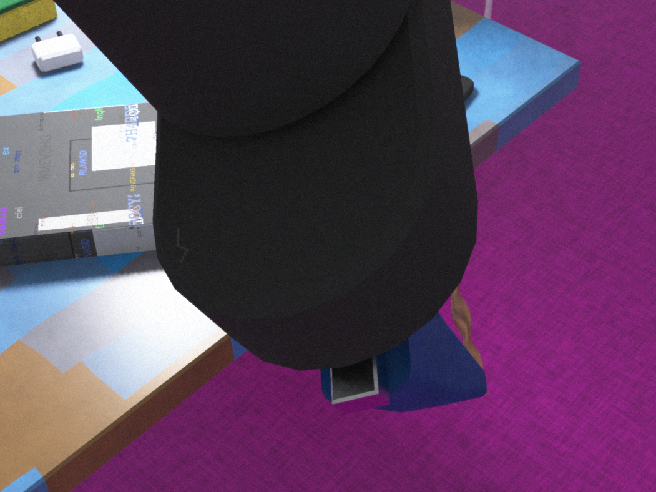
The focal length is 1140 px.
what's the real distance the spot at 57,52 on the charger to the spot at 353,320 I get 32.7 inches.
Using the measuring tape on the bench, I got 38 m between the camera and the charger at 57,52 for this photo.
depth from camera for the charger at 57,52 That 38 m doesn't fit this picture. I'd estimate 37.8 inches.
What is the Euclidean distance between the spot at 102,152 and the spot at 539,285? Close to 53.6 inches.
